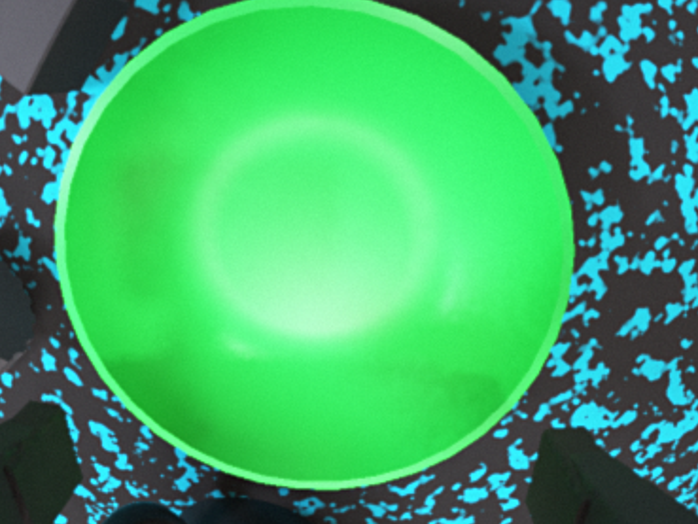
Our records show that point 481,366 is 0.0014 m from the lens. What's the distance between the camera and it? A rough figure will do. About 0.15 m, going by the photo. Is 0.0014 m a typo?
